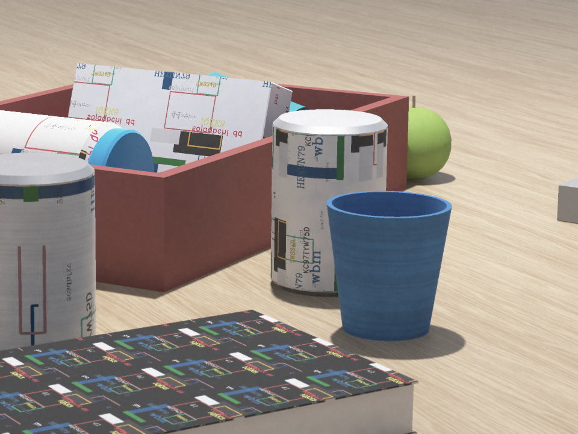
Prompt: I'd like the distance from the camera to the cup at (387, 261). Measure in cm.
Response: 110.1

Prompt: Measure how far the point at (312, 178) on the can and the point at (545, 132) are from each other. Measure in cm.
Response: 65.2

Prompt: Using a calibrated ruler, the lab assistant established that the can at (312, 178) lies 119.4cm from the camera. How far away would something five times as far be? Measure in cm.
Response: 597

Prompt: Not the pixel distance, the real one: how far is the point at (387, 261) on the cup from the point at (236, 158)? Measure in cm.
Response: 21.5

